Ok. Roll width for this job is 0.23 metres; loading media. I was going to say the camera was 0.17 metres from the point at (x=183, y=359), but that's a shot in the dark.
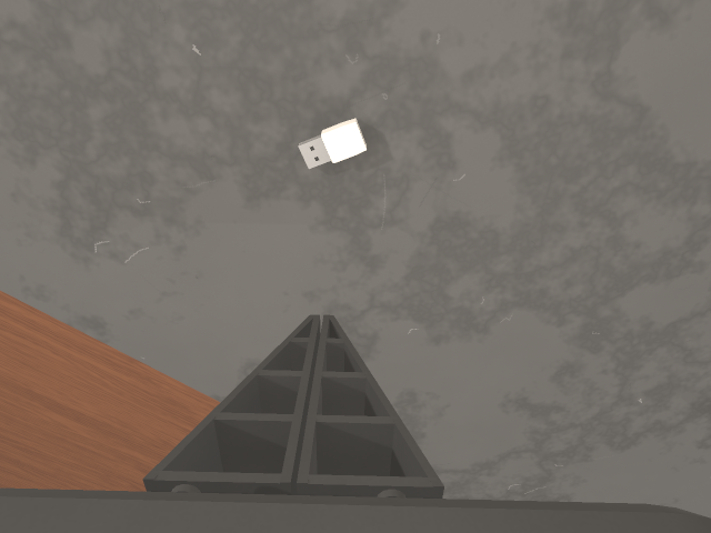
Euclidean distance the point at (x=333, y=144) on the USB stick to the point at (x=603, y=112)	0.12 metres
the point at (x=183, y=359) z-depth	0.3 metres
